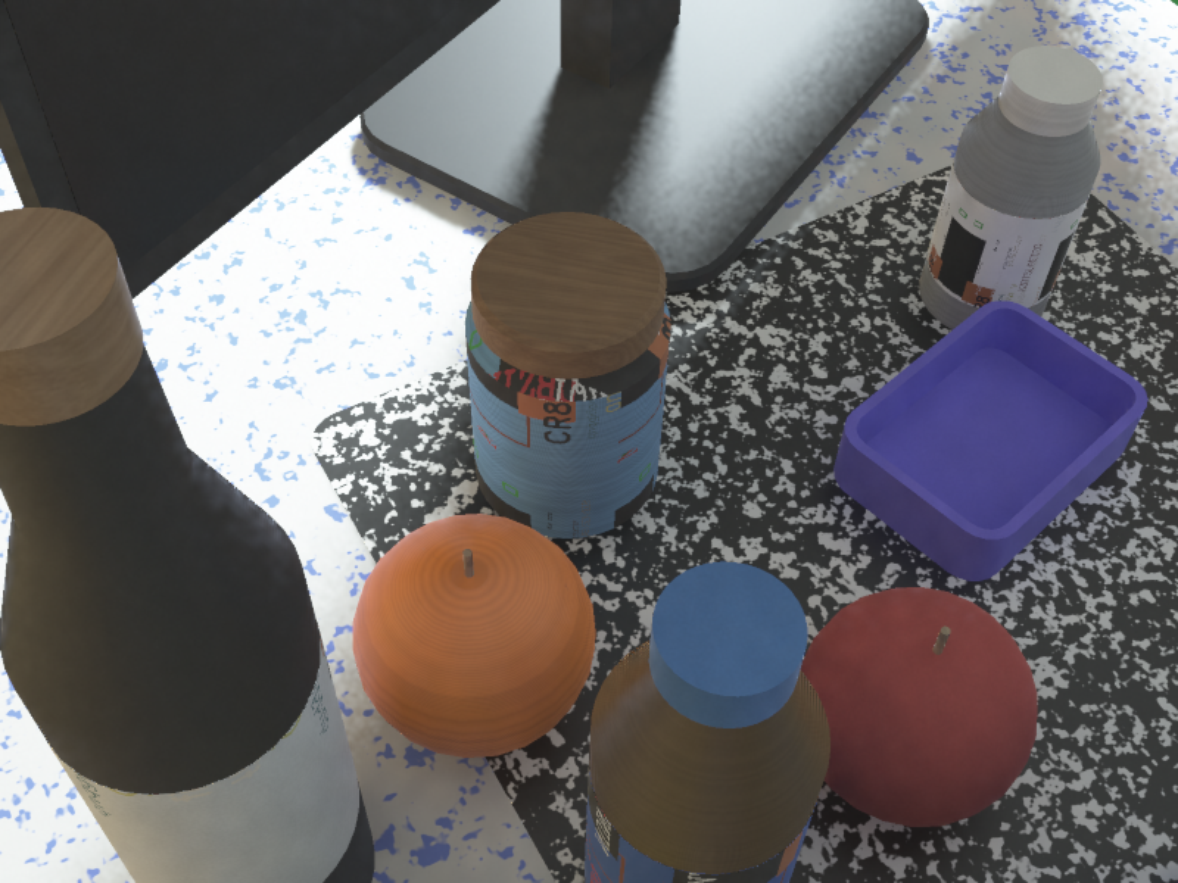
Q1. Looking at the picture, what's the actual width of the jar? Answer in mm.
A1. 58 millimetres

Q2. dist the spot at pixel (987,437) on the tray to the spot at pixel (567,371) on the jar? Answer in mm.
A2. 171 millimetres

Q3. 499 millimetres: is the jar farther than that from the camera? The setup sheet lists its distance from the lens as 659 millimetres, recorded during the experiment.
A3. yes

